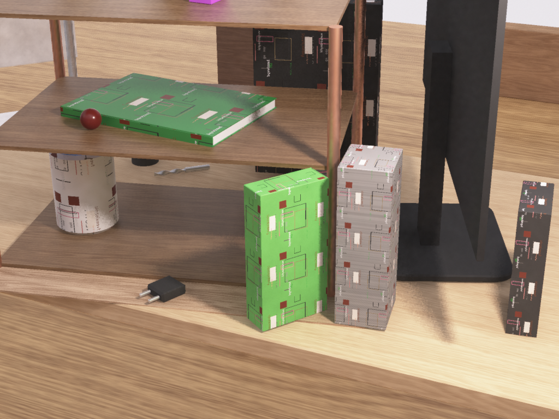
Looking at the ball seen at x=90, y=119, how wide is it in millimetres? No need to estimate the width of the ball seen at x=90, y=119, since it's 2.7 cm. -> 27 mm
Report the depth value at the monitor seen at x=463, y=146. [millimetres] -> around 1159 mm
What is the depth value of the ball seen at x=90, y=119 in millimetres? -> around 1293 mm
